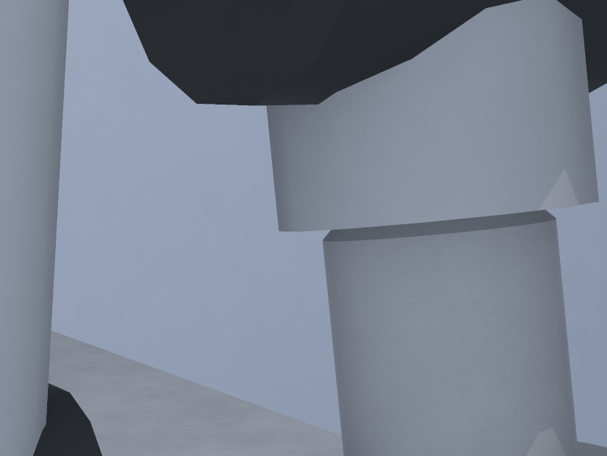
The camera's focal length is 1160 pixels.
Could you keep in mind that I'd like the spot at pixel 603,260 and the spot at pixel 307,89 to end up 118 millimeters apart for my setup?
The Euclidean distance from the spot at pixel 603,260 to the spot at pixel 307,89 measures 2889 millimeters.
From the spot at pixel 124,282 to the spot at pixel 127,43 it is 530 millimeters.
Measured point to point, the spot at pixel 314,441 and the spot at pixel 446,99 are 946 millimeters apart.
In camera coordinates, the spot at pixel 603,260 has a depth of 3008 millimeters.
